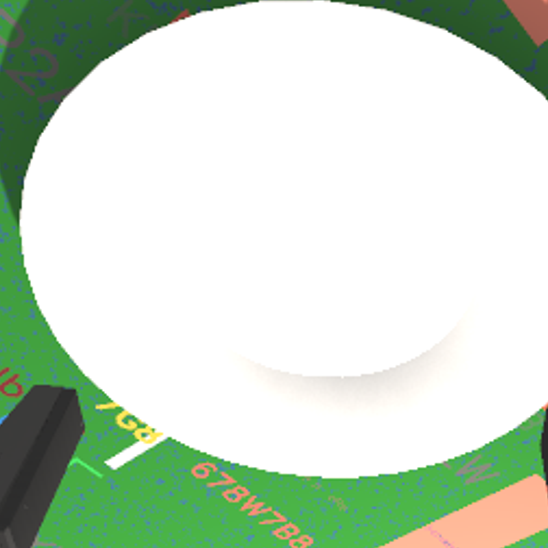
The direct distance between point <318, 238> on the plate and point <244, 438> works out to 7.8 cm.
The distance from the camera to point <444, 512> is 29.9 cm.
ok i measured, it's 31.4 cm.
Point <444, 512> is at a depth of 31.4 cm.
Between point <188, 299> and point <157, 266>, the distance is 1.5 cm.
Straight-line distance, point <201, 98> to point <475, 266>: 9.4 cm.
